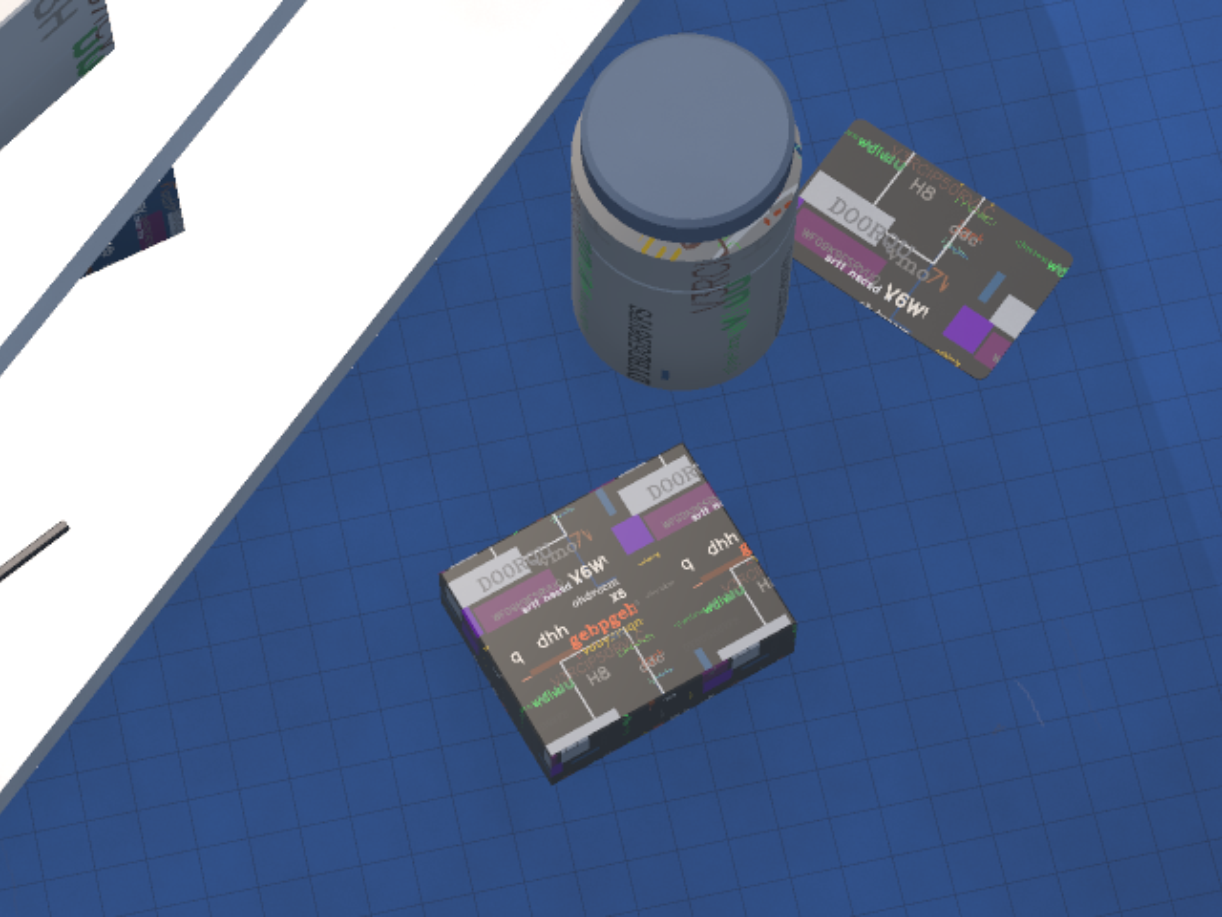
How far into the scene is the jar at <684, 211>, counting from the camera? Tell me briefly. The range from the camera to the jar at <684, 211> is 1.41 meters.
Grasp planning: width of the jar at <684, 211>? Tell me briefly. The width across the jar at <684, 211> works out to 0.07 meters.
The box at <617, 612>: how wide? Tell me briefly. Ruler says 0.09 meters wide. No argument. The true width of the box at <617, 612> is 0.09 meters.
